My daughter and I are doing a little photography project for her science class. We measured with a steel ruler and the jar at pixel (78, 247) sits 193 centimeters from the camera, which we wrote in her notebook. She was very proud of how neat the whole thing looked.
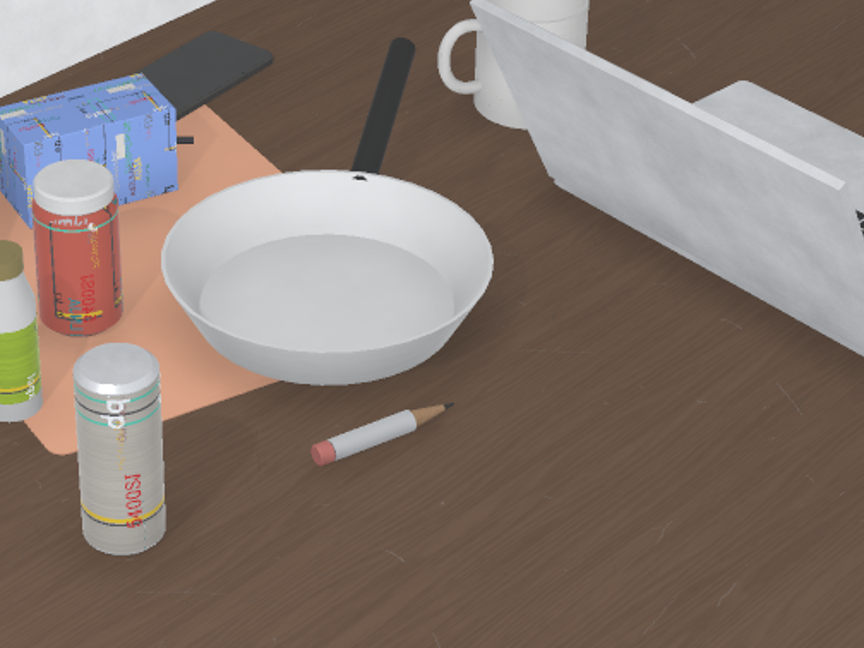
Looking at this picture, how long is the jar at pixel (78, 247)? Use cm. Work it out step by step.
Distance ≈ 193.0 cm (from the question)
Edge pixels: (71, 159), (83, 336)
Size in pixels = √((83 − 71)² + (336 − 159)²) = 177 px
Focal length ≈ 2450 px
Actual size = distance × size in pixels / focal length = 193.0 × 177 / 2450 = 13.9 cm
